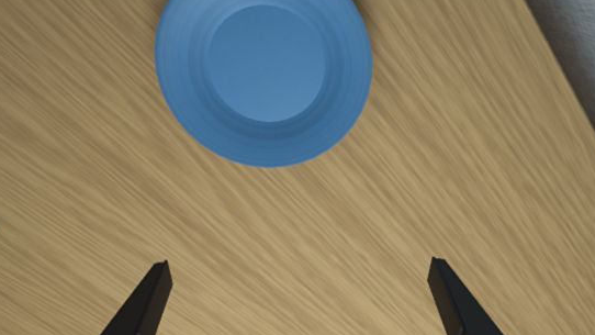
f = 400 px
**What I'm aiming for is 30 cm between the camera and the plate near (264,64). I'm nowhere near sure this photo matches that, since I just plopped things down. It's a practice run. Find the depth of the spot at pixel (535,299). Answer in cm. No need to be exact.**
46 cm from the camera.

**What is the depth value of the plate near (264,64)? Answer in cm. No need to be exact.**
Somewhere near 34 cm.

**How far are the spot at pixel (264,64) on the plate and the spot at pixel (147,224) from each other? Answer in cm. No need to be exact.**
It comes to 22 cm.

